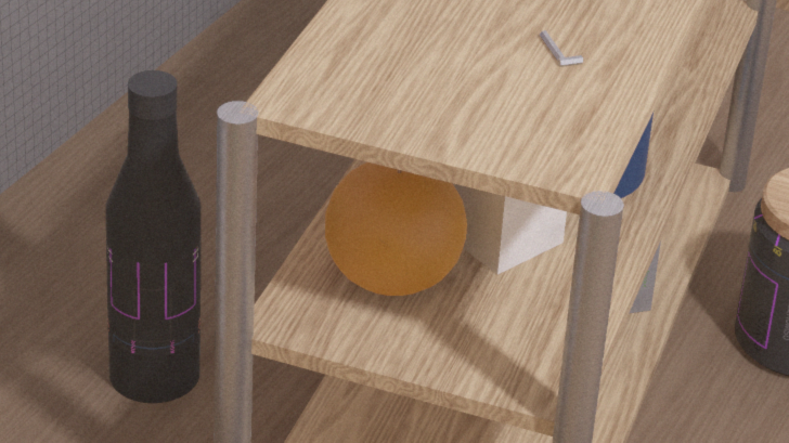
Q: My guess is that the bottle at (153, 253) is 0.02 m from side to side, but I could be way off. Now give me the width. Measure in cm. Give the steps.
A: Distance: about 136.2 cm
Endpoints: (106, 236), (201, 236)
Size in pixels = 201 - 106 = 95 px
Focal length: about 2160 px
True size = distance * size in pixels / focal length = 136.2 * 95 / 2160 = 6.0 cm
